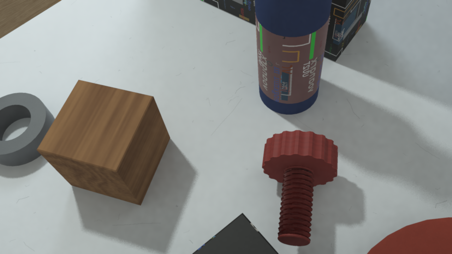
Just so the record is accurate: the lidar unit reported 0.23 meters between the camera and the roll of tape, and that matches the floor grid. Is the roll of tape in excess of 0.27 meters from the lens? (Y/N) N
